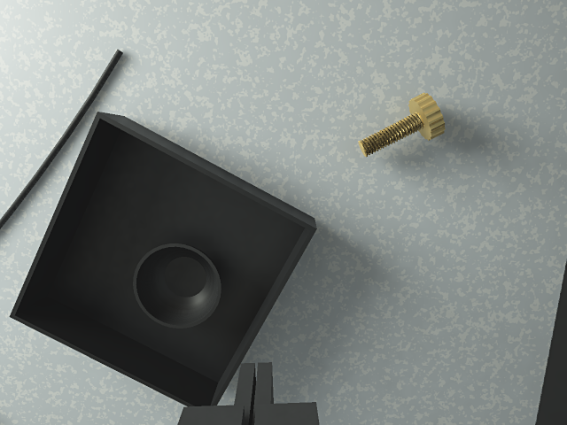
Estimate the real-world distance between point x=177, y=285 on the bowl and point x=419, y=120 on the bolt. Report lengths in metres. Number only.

0.267

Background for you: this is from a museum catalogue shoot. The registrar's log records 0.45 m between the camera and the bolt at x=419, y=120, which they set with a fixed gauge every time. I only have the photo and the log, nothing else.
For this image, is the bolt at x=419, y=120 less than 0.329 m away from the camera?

no

